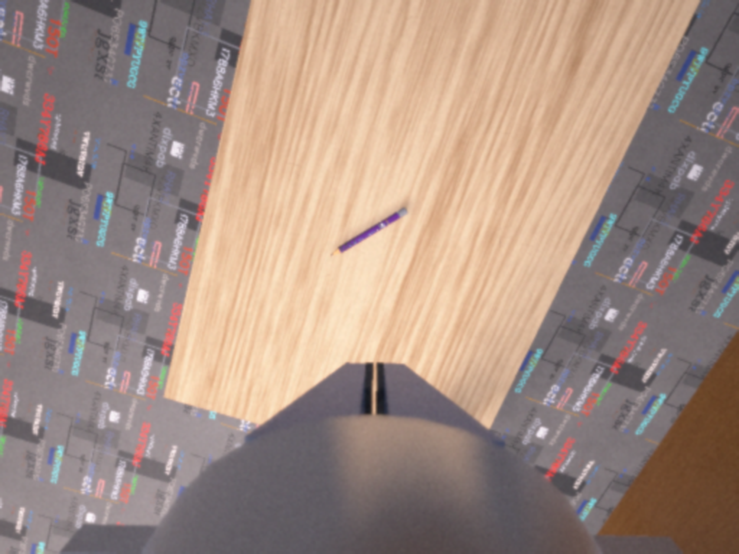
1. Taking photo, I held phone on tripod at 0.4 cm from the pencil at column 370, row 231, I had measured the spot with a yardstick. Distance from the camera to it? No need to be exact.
I think there's been a mix-up: it looks like 0.4 meters, not 0.4 cm.
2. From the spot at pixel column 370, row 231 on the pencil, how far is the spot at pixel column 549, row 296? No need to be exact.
Around 0.21 meters.
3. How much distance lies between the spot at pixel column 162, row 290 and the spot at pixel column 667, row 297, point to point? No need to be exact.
Somewhere around 0.56 meters.
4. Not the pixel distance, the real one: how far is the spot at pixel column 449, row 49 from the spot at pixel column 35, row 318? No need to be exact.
approx 0.53 meters
